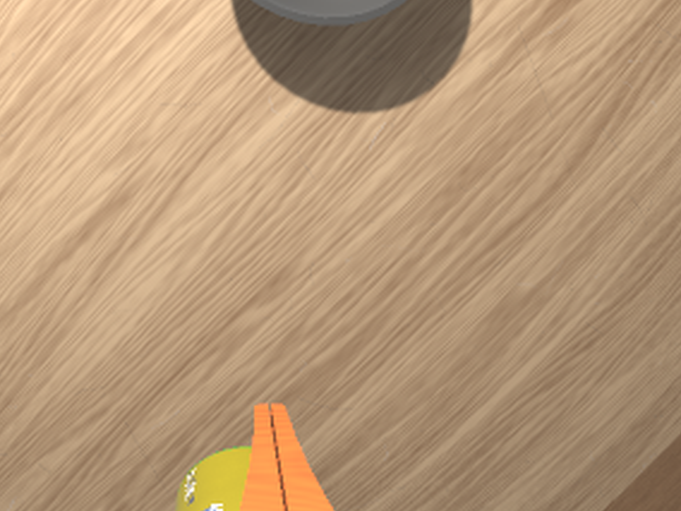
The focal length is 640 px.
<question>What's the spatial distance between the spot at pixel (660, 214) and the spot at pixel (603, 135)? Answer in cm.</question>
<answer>about 5.3 centimetres</answer>
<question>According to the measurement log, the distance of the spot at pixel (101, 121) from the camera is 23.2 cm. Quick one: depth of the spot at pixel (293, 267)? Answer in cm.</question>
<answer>about 26.1 centimetres</answer>
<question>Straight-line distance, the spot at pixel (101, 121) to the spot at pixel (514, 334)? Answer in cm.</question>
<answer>about 20.3 centimetres</answer>
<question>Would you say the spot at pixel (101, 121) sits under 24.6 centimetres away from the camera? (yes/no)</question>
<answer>yes</answer>
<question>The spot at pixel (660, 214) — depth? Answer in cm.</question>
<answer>about 29 centimetres</answer>
